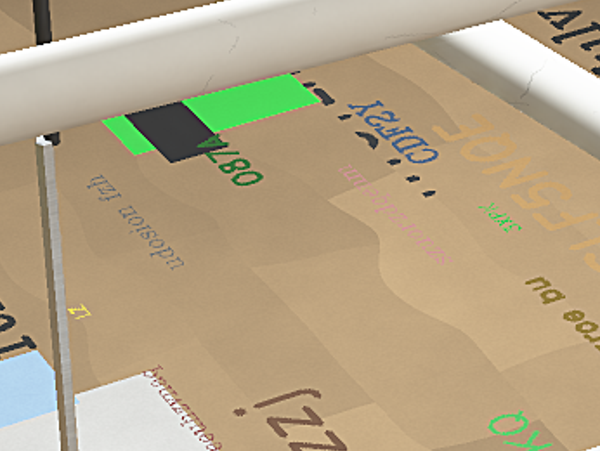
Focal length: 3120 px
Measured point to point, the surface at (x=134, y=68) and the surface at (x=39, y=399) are 40 centimeters apart.
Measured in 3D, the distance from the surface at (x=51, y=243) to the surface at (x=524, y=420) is 20 centimeters.
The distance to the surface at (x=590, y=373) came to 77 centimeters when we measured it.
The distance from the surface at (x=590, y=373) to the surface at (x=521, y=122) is 12 centimeters.
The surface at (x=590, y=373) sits 77 centimeters from the camera.
